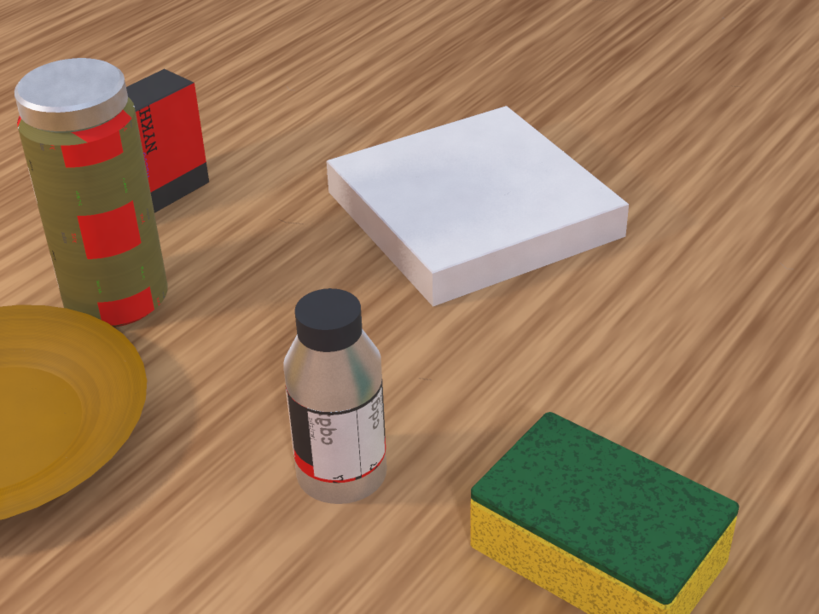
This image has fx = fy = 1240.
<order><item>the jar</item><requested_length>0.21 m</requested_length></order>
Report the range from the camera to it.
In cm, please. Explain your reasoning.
Physical size ≈ 15.2 cm
Opposite edges: (61, 59), (127, 324)
Apparent size = √((127 − 61)² + (324 − 59)²) = 273 px
Depth = focal length × physical size / apparent size = 1240 × 15.2 / 273 = 69.0 cm
